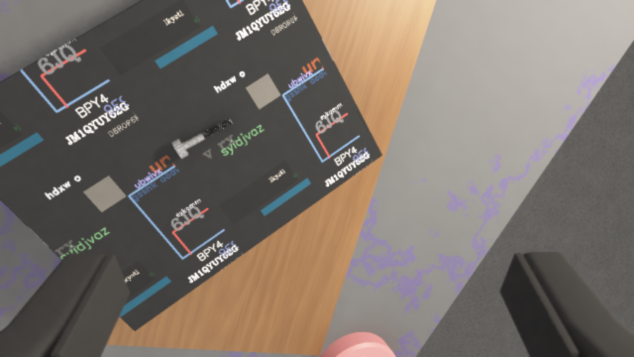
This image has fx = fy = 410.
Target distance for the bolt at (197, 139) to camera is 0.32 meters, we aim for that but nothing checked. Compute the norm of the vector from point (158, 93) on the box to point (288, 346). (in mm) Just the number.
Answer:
268
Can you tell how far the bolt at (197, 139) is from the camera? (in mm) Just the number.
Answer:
256
